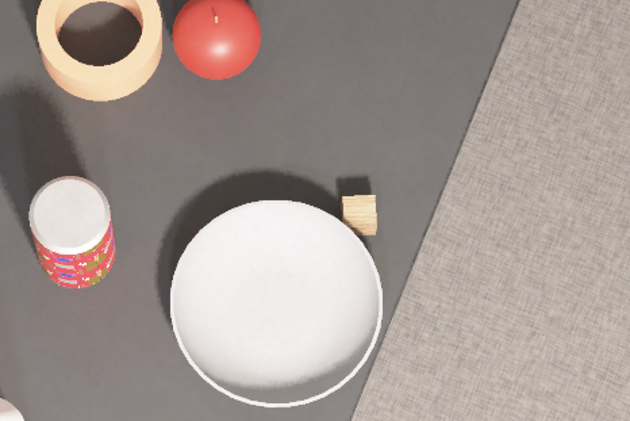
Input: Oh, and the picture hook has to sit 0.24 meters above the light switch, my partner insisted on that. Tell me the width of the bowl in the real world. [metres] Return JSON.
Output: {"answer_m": 0.18}
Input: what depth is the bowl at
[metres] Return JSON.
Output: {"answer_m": 2.41}
